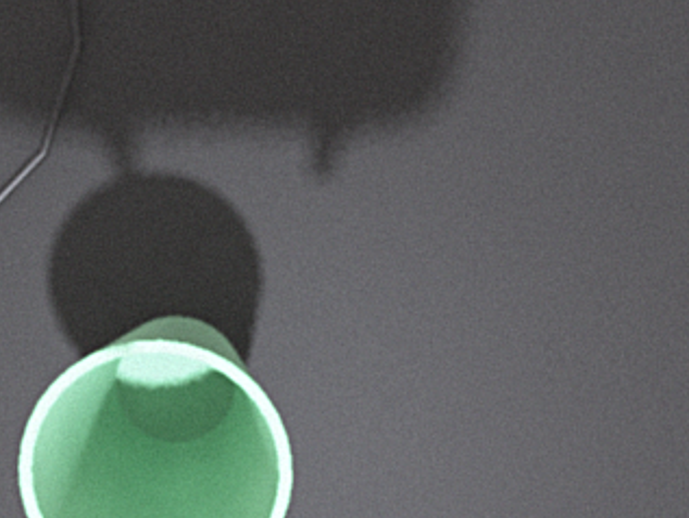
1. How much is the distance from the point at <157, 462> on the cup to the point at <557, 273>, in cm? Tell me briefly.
They're about 16.9 cm apart.
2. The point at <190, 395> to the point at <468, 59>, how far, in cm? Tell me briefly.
Looks like 16.4 cm.
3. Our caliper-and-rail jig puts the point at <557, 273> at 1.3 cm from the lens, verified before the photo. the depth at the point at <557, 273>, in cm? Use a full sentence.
Roughly 36.3 cm. The 1.3 cm figure must have the wrong number or unit.
